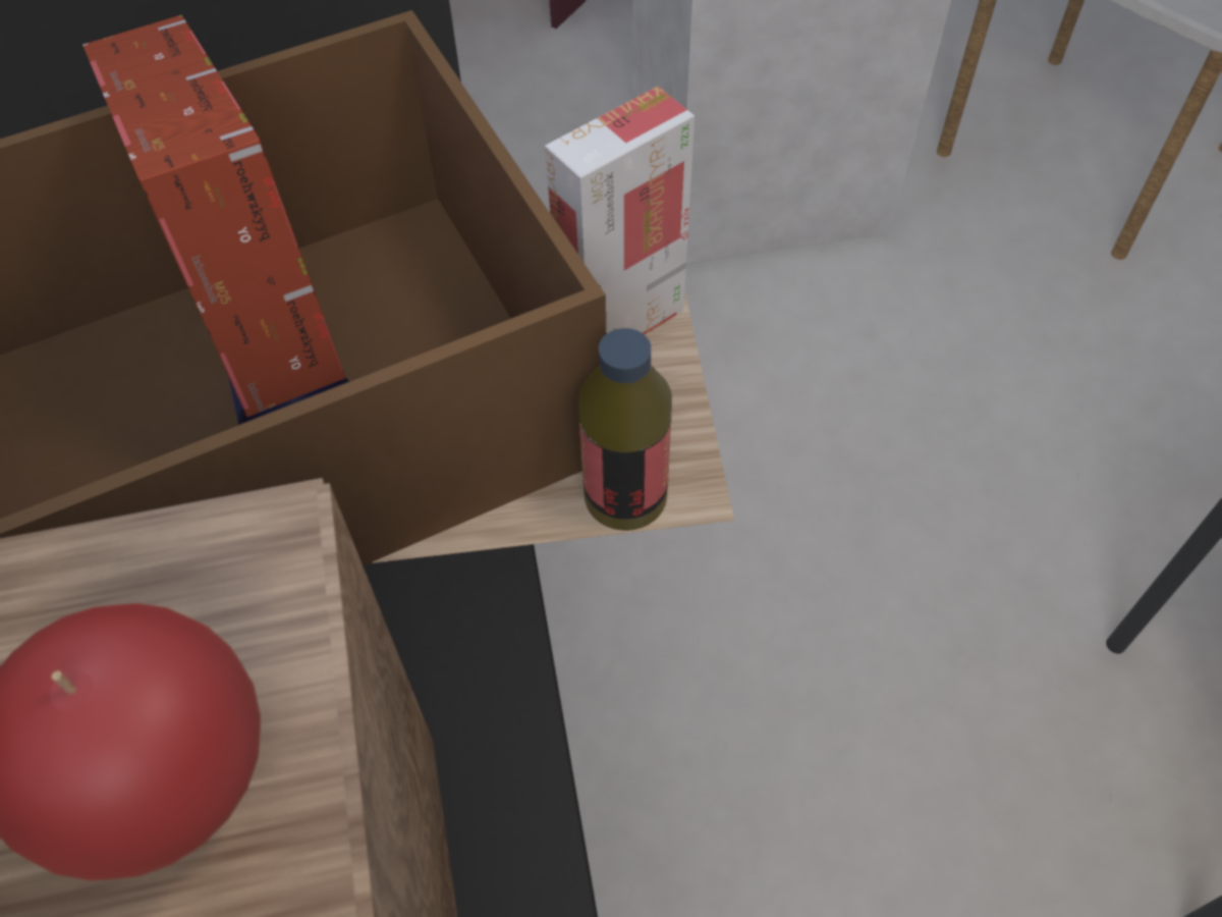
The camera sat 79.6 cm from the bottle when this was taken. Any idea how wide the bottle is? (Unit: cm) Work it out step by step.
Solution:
Depth ≈ 79.6 cm, as given
Edge pixels: (579, 429), (670, 429)
Apparent size = 670 - 579 = 91 px
Focal length ≈ 1150 px
Physical size = depth × apparent size / focal length = 79.6 × 91 / 1150 = 6.3 cm
